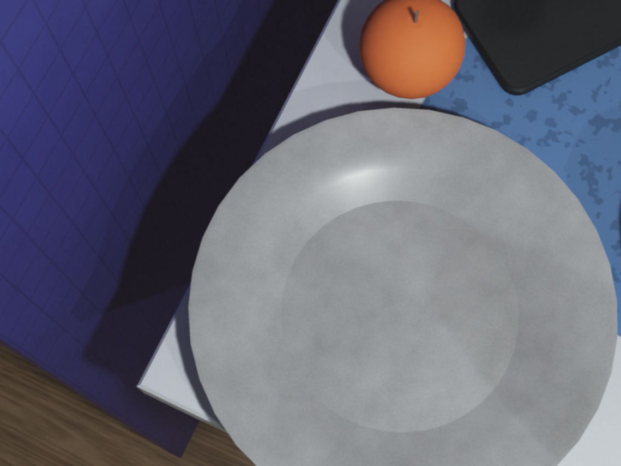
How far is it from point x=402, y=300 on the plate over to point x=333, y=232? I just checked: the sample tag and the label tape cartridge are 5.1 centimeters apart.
roughly 5.6 centimeters
